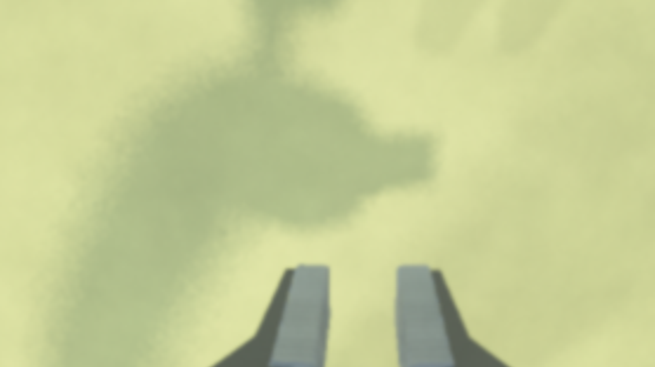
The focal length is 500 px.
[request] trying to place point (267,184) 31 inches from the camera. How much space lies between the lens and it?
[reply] 7.7 inches.
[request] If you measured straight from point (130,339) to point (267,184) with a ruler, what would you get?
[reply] 4.2 inches.
